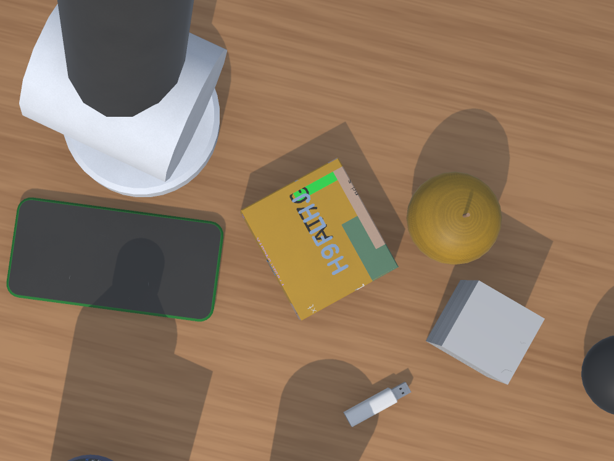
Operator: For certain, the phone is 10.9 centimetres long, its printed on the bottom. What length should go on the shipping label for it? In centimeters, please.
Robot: 10.9cm
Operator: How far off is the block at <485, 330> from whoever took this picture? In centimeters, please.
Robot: 48.5cm
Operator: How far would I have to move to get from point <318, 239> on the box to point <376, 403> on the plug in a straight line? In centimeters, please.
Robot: 9cm
